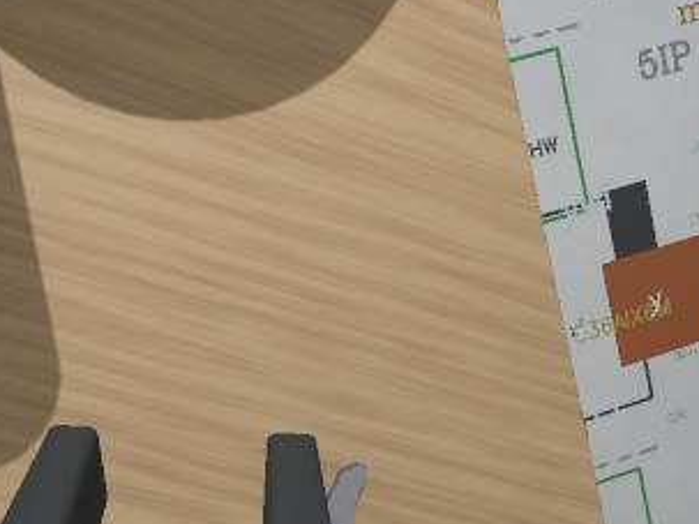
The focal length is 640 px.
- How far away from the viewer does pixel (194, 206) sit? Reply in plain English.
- Pixel (194, 206) has a depth from the camera of 13.1 centimetres.
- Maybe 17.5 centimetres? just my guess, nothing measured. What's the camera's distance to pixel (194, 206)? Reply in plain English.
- The camera is separated from pixel (194, 206) by 13.1 centimetres.
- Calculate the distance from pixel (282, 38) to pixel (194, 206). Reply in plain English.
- In the real scene, pixel (282, 38) and pixel (194, 206) are separated by 3.9 centimetres, point to point.
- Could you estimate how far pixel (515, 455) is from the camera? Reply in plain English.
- Along the camera's viewing axis, pixel (515, 455) is 15.3 centimetres out.
